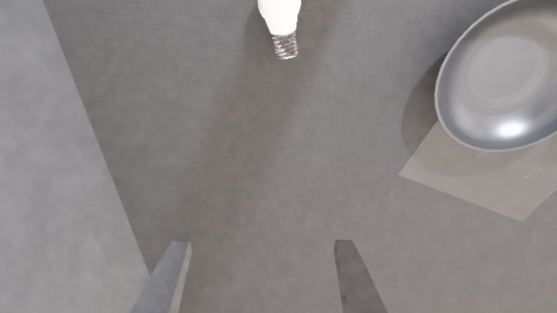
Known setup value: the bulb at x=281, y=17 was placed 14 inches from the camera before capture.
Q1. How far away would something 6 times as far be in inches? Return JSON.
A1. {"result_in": 84}

